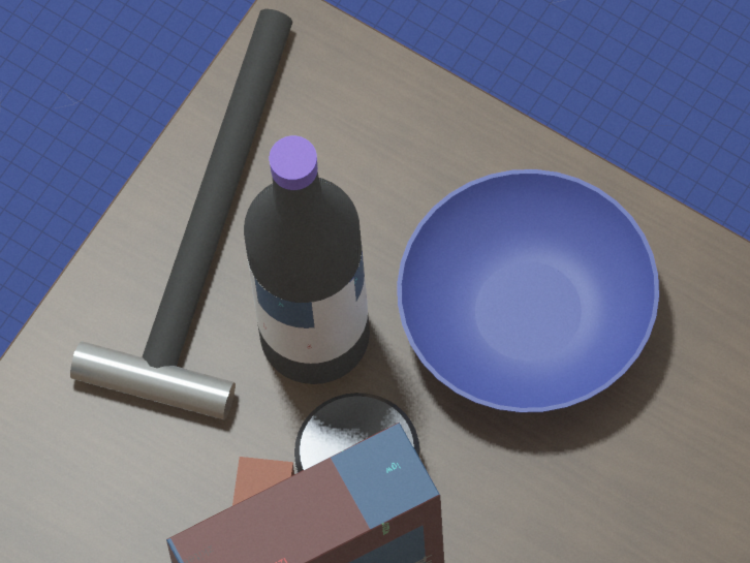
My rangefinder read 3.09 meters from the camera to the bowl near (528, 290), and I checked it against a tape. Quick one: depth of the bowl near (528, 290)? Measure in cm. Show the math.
Depth = 309.0 cm (as stated)
No estimate is needed, so the answer is 309.0 cm.
